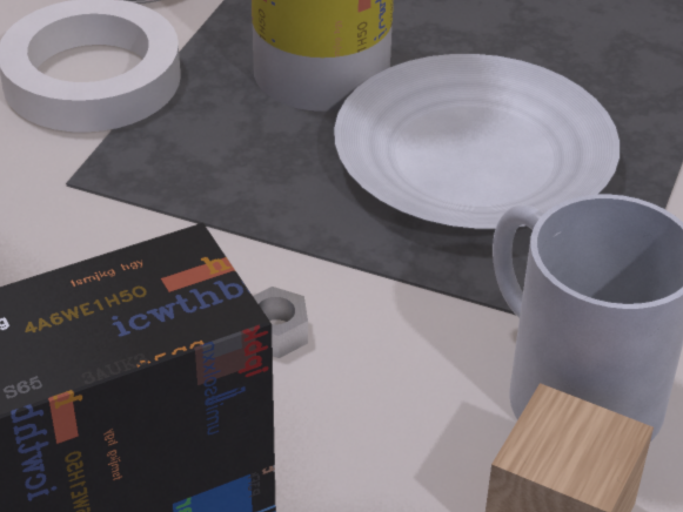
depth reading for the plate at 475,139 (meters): 0.885
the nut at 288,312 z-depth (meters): 0.77
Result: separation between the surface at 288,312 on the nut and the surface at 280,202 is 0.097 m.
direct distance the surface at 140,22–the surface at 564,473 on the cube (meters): 0.453
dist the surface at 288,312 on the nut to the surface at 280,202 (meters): 0.097
